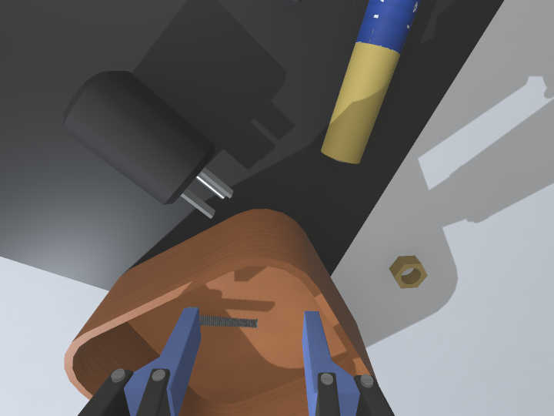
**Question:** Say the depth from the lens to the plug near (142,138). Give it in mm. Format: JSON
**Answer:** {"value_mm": 108}

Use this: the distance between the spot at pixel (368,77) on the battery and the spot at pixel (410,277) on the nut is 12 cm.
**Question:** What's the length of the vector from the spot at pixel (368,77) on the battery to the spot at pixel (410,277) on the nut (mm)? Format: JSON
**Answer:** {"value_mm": 120}

